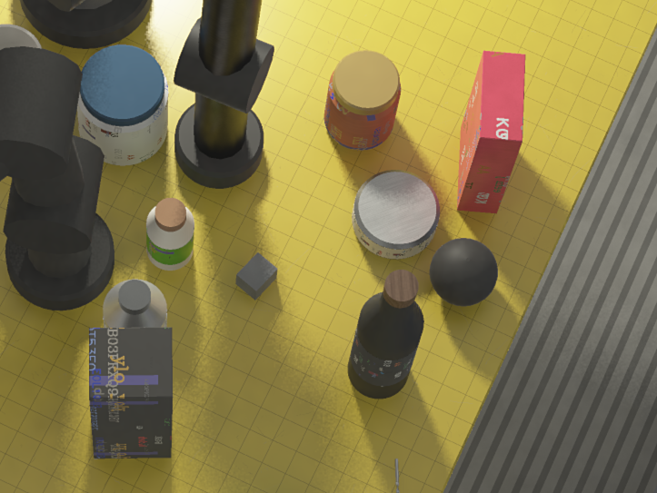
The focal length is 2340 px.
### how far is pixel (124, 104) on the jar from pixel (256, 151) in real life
0.15 meters

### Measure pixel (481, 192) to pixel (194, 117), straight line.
0.29 meters

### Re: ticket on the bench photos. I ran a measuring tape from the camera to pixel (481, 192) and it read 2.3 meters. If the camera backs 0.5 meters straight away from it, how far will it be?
2.8 meters

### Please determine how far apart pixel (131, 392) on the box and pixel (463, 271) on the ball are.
0.38 meters

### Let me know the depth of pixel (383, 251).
2.3 meters

